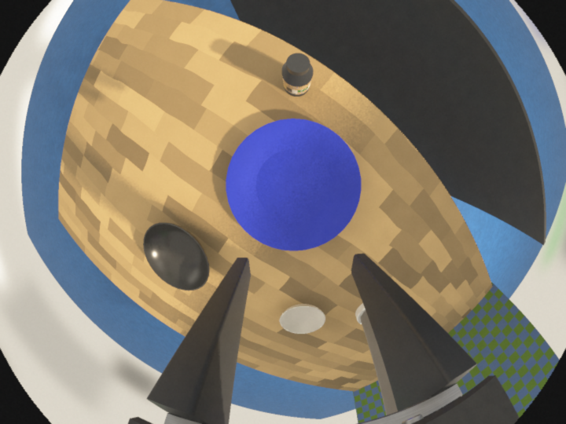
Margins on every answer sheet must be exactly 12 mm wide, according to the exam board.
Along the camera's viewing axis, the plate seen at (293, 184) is 342 mm out.
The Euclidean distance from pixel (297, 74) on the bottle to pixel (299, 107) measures 94 mm.
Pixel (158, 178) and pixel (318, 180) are 328 mm apart.
